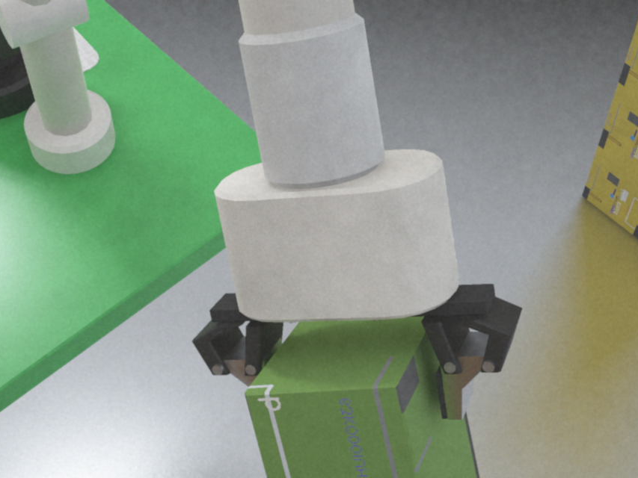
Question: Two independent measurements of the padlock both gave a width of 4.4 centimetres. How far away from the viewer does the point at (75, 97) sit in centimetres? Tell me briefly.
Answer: I'd estimate 92.7 centimetres.

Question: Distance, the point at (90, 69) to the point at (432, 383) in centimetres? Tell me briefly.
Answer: Somewhere around 65.7 centimetres.

